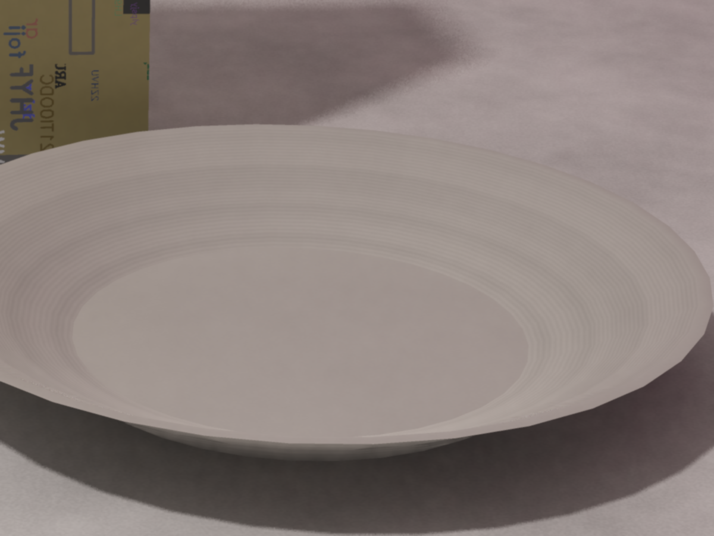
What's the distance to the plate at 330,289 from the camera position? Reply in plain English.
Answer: The plate at 330,289 sits 544 mm from the camera.
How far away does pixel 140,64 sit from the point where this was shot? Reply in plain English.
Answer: Relative to the camera, pixel 140,64 sits at a depth of 598 mm.
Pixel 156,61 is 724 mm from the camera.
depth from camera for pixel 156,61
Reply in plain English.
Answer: The camera sees pixel 156,61 at a depth of 724 mm.
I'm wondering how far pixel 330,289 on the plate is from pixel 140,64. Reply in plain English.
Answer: Measured point to point, pixel 330,289 on the plate and pixel 140,64 are 97 mm apart.
